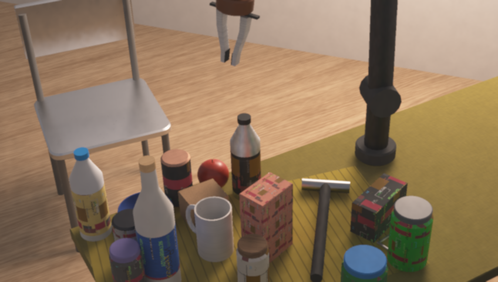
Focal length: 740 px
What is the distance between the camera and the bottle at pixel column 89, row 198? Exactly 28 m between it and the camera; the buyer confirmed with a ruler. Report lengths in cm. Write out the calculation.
28 m can't be right, so I'll go by the picture.
Actual size ≈ 6.7 cm
Endpoints: (72, 197), (105, 191)
Apparent size = √((105 - 72)² + (197 - 191)²) = 34 px
Depth = focal length · actual size / apparent size = 740 · 6.7 / 34 = 145.8 cm
